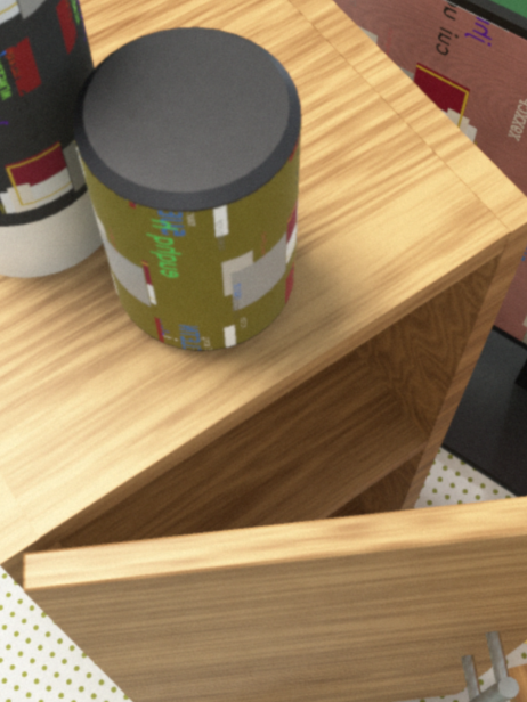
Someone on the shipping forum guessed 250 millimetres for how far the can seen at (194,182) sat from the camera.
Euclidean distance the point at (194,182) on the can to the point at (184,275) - 46 millimetres
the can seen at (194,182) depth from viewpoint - 313 millimetres
